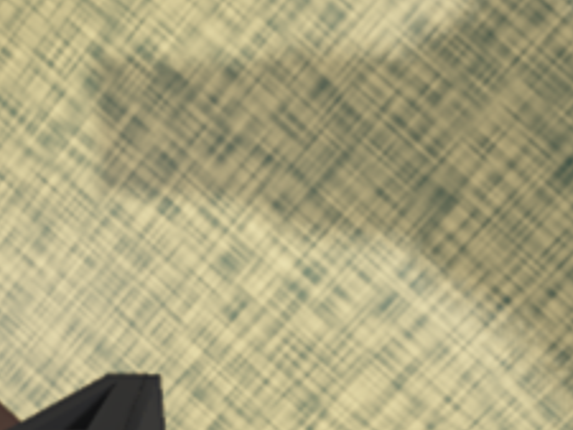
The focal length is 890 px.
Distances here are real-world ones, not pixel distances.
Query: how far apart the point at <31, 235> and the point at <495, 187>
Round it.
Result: Approximately 11 cm
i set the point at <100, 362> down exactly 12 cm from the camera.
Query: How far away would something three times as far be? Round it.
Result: 36 cm
